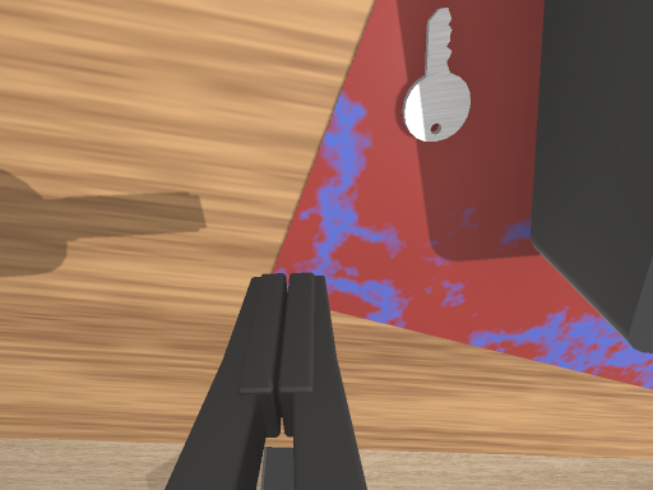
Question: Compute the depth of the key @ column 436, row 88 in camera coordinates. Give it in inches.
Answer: 4.7

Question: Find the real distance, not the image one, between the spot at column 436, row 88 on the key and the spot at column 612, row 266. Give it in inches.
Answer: 3.2

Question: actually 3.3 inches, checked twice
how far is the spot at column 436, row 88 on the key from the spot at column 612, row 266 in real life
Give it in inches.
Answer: 3.3

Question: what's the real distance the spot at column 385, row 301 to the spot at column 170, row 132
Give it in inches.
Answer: 5

